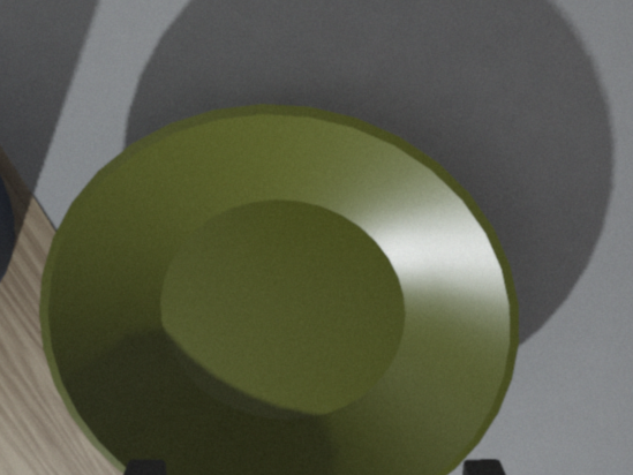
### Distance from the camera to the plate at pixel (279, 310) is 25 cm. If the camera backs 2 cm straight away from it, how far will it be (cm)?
27 cm

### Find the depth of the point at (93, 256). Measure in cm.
22.7 cm

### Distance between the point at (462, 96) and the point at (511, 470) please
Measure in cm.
17.8 cm

